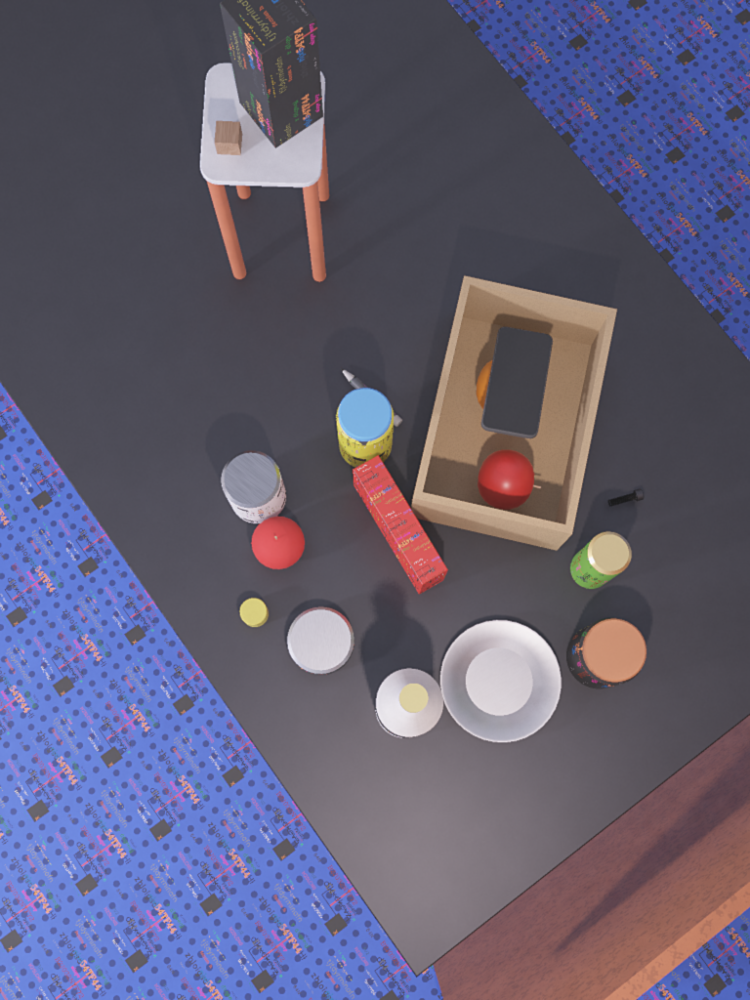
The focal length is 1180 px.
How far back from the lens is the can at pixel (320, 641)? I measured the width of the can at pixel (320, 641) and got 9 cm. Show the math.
Physical span = 9.0 cm (from the question)
Endpoints: (287, 641), (354, 641)
Apparent span = 354 - 287 = 67 px
Distance = focal length * physical span / apparent span = 1180 * 9.0 / 67 = 158.5 cm
